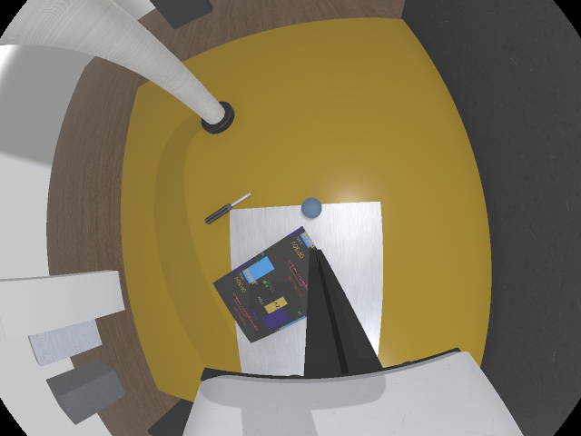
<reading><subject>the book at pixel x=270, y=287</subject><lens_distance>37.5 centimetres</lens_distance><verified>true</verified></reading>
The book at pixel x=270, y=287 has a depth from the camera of 37.5 centimetres.
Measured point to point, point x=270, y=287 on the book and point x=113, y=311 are 165.6 centimetres apart.
